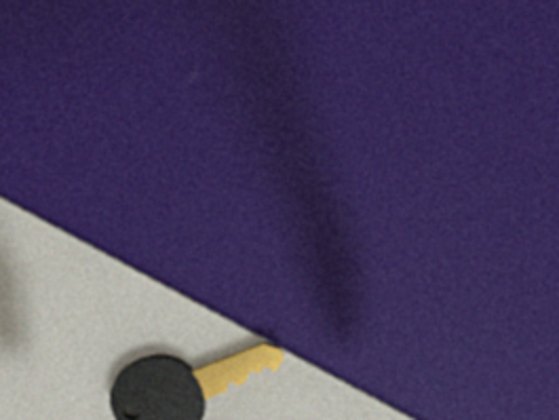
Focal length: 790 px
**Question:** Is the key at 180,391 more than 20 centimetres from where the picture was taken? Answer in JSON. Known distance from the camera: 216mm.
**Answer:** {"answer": true}

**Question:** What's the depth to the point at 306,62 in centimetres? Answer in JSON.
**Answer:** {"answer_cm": 20.8}

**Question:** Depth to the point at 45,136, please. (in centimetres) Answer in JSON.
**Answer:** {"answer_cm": 20.8}

